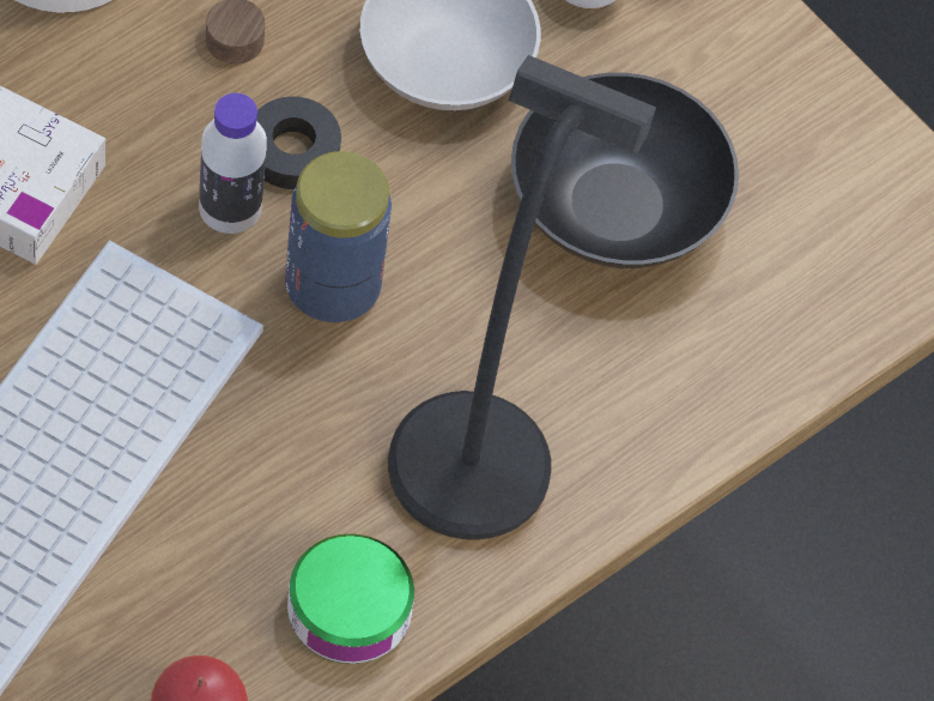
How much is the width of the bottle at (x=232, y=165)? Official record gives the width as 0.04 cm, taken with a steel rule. Roughly 0.04 m. The 0.04 cm figure must have the wrong number or unit.
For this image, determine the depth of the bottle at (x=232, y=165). 2.71 m.
